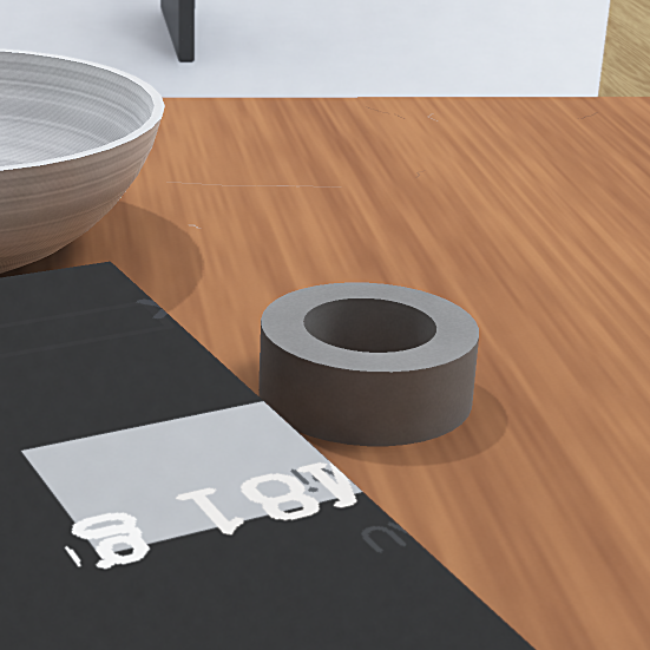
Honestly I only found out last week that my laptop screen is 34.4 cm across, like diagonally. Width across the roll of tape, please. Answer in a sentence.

The physical width of the roll of tape comes out to 5 cm.

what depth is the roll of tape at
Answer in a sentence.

The range from the camera to the roll of tape is 34.5 cm.

